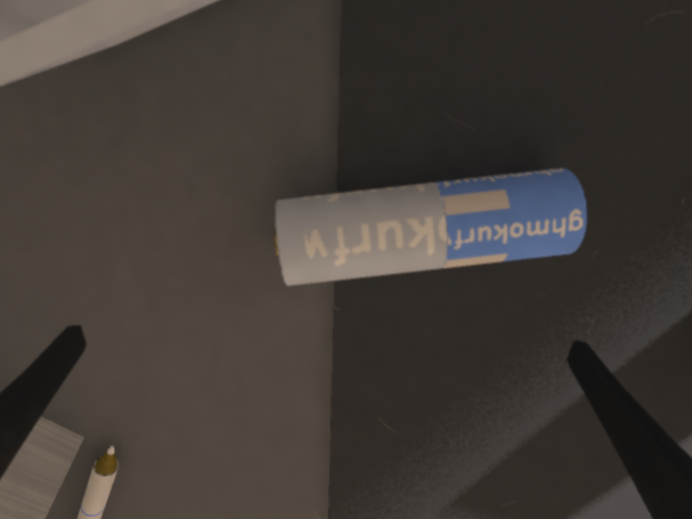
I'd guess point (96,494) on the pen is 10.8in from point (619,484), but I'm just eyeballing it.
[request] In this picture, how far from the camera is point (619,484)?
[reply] 7.8in
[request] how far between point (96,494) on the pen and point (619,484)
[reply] 8.2in
